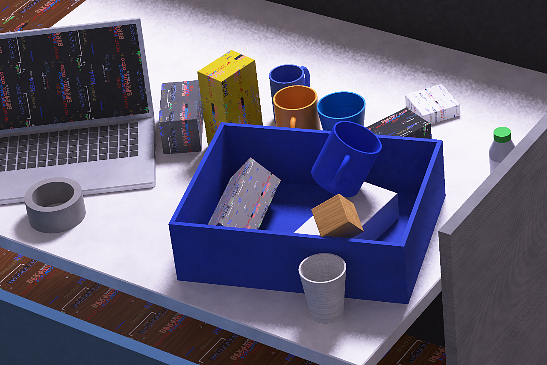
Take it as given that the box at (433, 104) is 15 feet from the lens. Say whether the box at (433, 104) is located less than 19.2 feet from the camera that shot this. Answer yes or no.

yes

